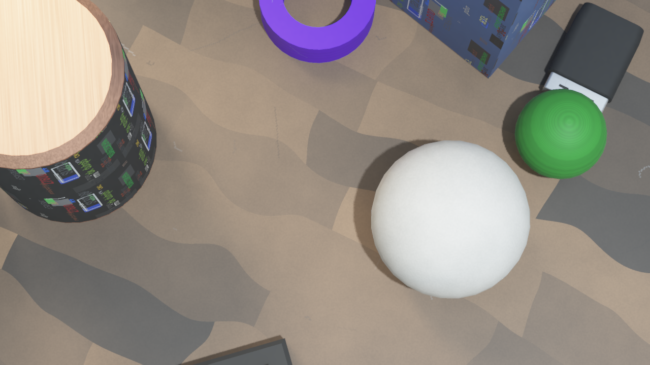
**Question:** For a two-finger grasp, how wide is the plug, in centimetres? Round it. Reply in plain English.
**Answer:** Somewhere near 3cm.

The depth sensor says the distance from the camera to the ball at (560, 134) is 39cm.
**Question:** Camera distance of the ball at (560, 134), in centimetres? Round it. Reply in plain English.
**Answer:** You said it's 39cm.

